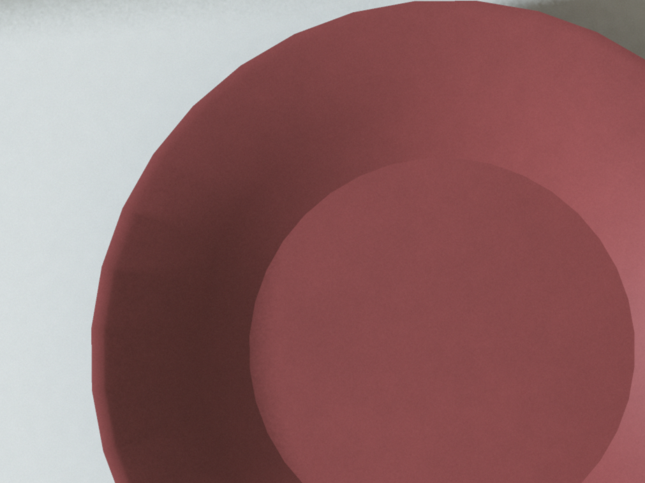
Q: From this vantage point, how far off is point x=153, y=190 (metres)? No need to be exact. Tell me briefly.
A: Somewhere near 0.4 meters.
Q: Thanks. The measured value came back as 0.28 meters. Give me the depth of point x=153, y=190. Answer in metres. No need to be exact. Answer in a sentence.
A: The depth is 0.28 meters.
